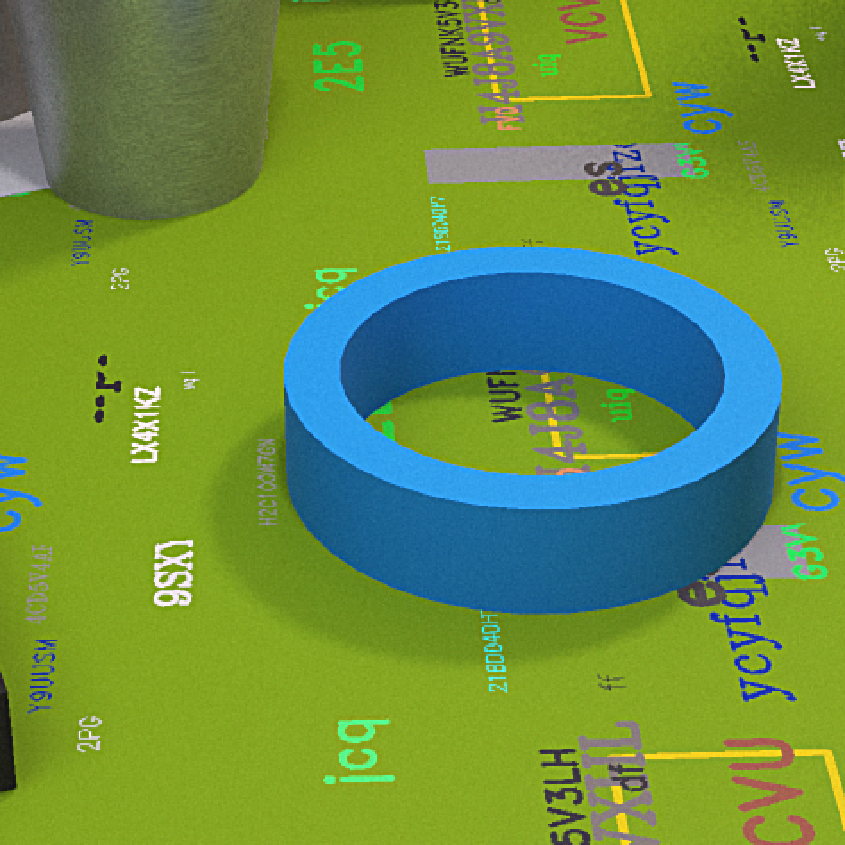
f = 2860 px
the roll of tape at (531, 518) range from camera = 52.6 centimetres
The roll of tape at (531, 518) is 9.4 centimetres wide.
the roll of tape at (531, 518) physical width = 9.4 centimetres
